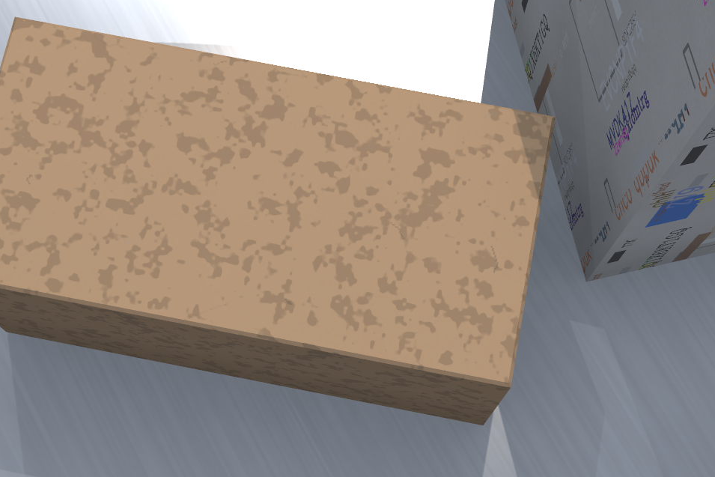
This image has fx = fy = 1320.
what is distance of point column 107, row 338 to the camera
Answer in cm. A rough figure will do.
33 cm.
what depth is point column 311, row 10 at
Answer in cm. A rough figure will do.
38 cm.
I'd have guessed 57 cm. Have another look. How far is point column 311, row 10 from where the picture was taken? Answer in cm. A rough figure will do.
38 cm.
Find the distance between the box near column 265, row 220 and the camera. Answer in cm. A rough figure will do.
30 cm.
